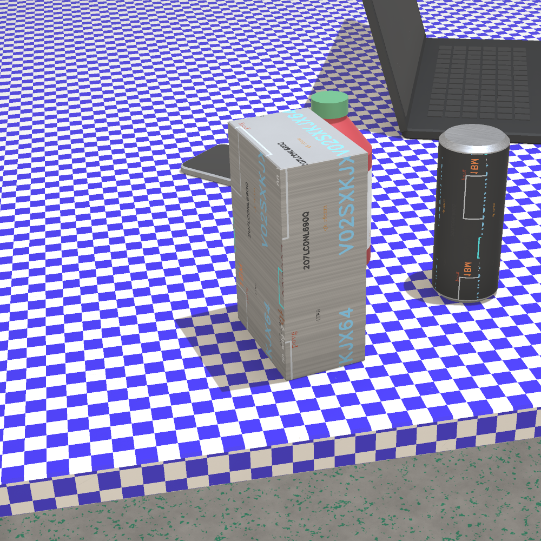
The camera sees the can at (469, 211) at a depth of 31 inches.
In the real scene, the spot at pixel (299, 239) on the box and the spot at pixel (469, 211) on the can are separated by 6 inches, point to point.
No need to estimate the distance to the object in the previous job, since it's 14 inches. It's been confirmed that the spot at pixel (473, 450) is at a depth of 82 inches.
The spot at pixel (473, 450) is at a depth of 82 inches.
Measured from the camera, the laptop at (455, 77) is 51 inches away.
